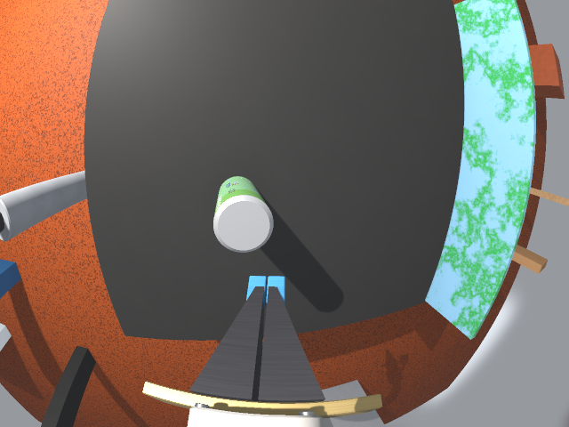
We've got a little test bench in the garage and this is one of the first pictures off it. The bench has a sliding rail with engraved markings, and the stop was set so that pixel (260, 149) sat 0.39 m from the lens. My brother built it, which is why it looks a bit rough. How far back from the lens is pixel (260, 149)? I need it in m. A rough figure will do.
0.39 m
